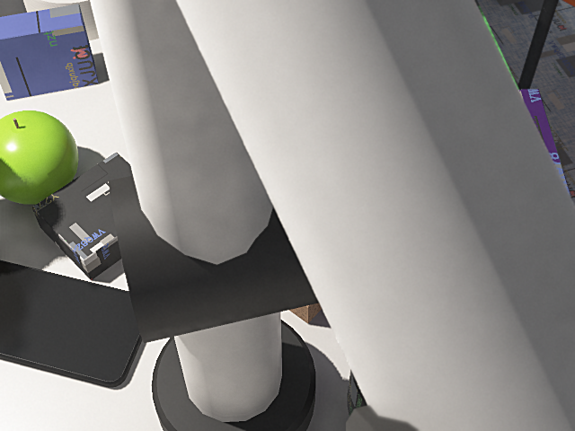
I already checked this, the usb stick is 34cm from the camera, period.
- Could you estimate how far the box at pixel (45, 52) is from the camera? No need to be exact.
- 73cm.
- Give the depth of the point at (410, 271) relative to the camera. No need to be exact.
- 17cm.
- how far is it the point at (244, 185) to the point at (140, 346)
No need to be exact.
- 30cm.
